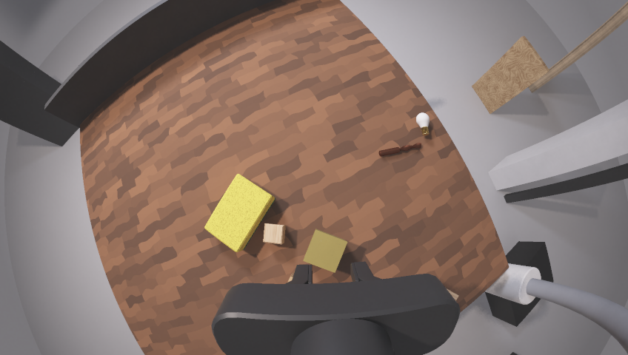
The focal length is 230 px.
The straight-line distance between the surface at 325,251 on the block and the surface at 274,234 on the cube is 8.4 cm.
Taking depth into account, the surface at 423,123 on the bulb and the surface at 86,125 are 85 cm apart.
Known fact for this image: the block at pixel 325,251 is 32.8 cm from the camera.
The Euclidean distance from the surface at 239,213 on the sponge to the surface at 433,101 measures 154.3 cm.
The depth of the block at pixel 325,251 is 32.8 cm.
